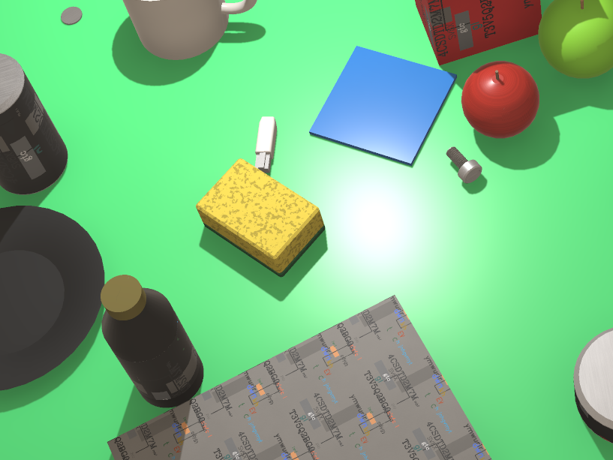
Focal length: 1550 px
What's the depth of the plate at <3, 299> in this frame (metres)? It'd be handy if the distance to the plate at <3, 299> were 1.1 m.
1.276 m
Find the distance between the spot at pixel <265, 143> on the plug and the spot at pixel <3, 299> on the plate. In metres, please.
0.251 m
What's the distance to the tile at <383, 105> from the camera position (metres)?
1.306 m
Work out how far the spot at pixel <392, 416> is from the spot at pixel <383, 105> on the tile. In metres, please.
0.291 m
